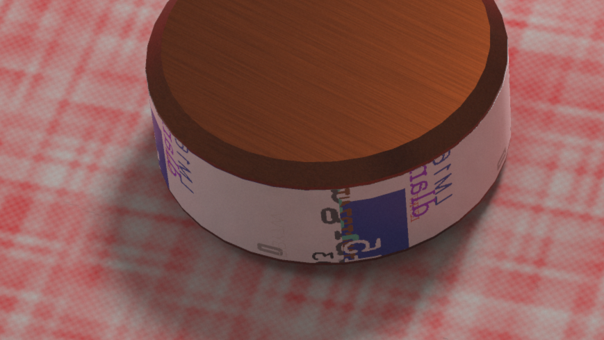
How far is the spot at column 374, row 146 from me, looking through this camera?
About 79.4 cm
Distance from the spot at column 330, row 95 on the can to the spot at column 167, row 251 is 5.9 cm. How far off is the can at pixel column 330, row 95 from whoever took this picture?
About 85.6 cm
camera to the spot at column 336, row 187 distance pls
About 84.1 cm
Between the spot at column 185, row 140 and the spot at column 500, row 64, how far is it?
About 8 cm
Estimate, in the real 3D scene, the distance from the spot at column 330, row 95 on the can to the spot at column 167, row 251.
5.9 cm
